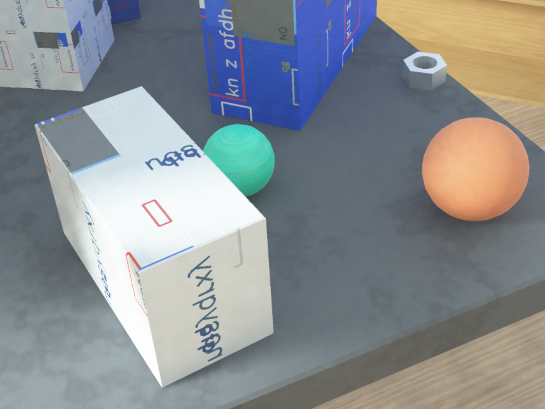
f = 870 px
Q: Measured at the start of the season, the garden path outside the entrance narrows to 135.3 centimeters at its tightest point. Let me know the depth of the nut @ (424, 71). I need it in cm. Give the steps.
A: Physical span: about 2.9 cm
Edges: (403, 68), (445, 73)
Apparent span = sqrt((445 - 403)^2 + (73 - 68)^2) = 42 px
Depth = focal length * physical span / apparent span = 870 * 2.9 / 42 = 60.1 cm
